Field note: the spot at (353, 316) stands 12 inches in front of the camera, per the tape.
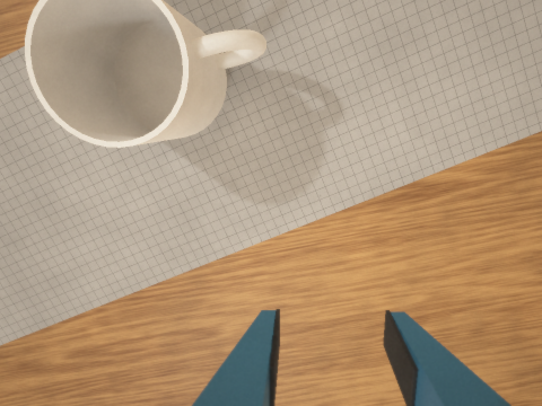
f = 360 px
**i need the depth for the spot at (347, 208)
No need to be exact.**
about 11 inches

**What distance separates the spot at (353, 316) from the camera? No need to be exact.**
12 inches

